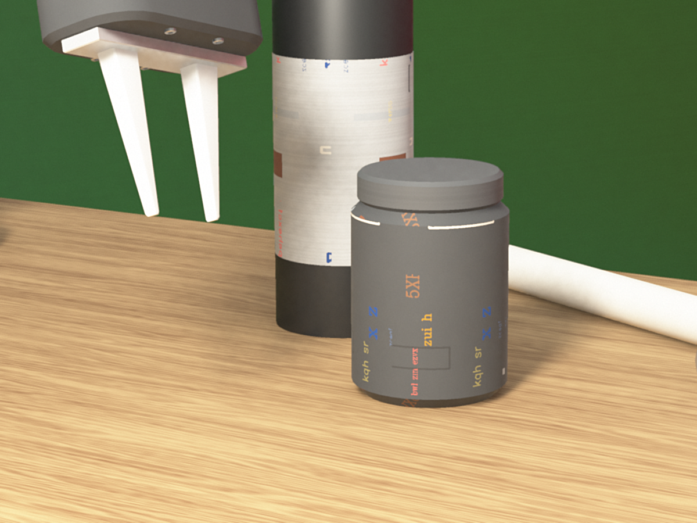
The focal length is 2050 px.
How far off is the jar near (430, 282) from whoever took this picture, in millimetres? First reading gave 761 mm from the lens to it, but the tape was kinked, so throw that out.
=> About 957 mm
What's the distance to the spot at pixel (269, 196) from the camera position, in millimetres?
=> About 3632 mm
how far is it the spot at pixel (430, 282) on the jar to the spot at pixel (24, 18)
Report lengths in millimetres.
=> About 2481 mm
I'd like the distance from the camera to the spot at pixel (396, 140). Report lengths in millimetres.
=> About 1092 mm
